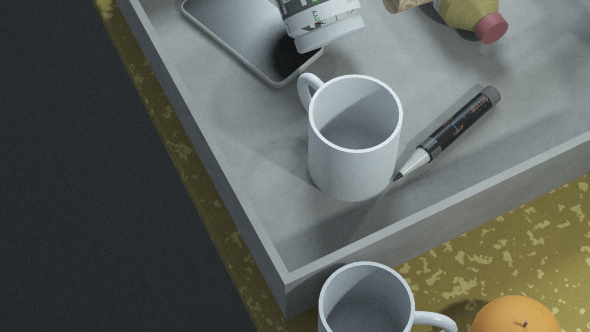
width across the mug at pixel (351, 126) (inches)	3
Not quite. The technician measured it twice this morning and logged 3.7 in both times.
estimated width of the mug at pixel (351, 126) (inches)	3.7
